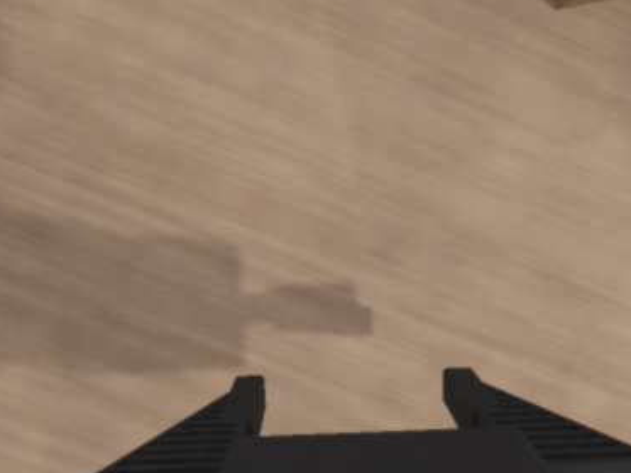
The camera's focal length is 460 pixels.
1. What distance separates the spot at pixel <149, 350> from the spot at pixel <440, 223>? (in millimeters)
approximately 145mm
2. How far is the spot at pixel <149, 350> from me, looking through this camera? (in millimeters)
approximately 210mm
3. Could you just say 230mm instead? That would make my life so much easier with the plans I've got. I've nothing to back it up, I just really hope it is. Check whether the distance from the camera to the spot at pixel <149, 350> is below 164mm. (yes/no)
no
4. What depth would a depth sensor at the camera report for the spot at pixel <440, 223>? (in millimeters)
approximately 205mm
